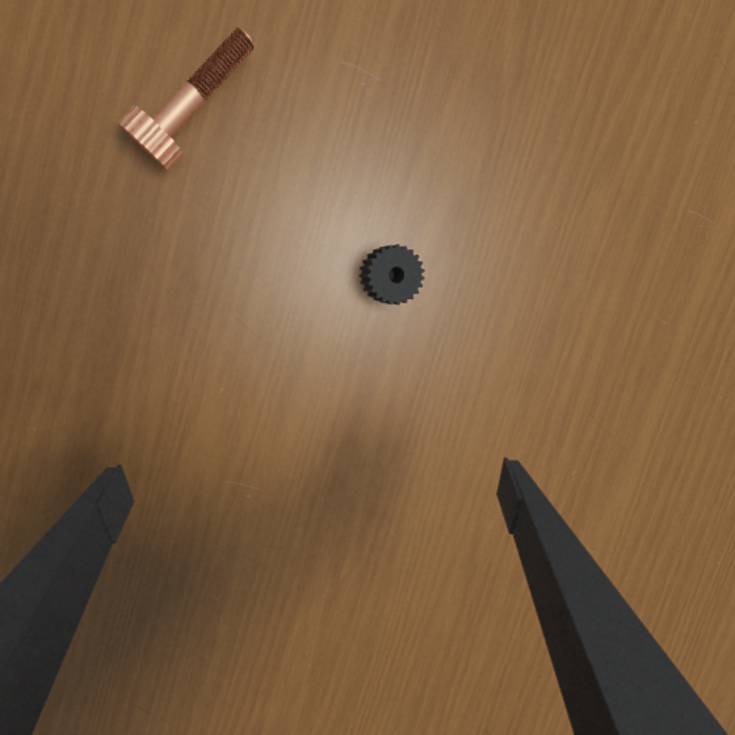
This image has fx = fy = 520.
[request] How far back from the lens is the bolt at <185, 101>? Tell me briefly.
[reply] Approximately 6.5 inches.
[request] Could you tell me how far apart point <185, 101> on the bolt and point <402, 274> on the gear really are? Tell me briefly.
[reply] 3.6 inches or so.
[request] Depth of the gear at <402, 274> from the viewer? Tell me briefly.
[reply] Somewhere near 7.5 inches.
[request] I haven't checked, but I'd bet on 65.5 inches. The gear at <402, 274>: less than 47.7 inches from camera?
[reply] Yep
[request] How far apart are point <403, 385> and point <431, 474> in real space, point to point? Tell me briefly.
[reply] It comes to 1.6 inches.
